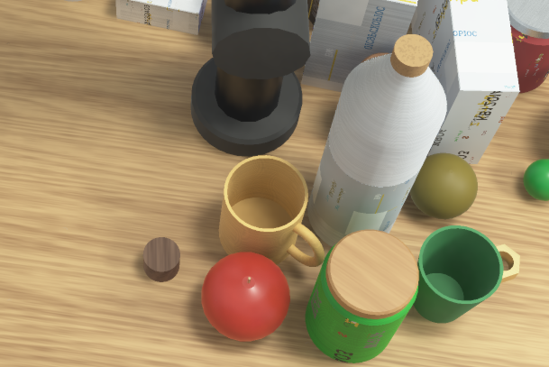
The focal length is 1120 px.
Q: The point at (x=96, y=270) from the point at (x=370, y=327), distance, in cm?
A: approximately 28.8 cm
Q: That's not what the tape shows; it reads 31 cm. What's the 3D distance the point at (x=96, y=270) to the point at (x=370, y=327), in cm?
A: 31 cm
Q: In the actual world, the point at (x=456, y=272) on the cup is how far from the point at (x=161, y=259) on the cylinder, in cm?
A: approximately 31.2 cm
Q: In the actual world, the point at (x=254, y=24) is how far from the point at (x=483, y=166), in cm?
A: approximately 37.5 cm
